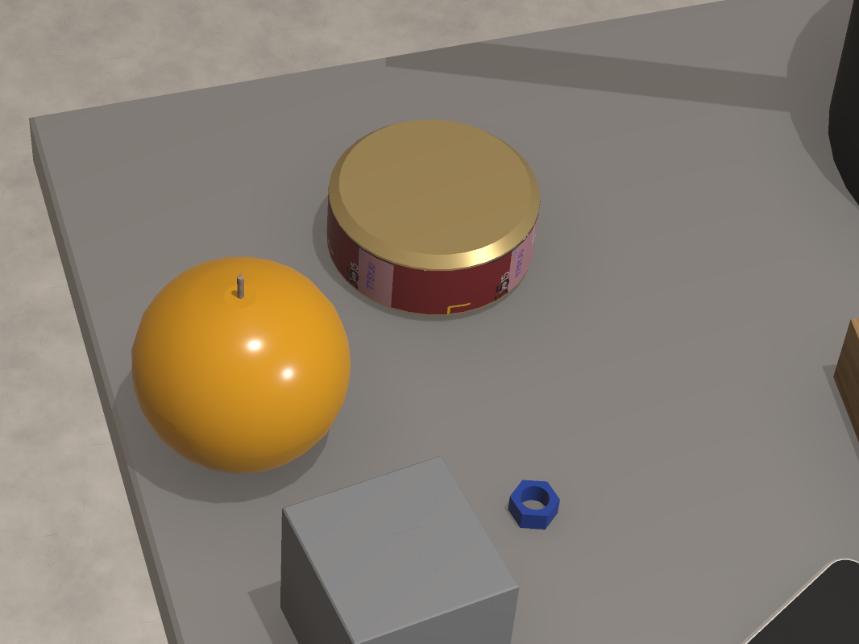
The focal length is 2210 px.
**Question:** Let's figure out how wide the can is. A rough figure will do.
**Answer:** 8 cm

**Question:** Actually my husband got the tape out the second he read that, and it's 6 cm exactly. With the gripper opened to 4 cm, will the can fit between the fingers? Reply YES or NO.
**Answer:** NO

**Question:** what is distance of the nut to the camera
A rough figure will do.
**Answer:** 59 cm

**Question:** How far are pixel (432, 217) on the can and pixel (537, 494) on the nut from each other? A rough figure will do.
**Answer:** 9 cm

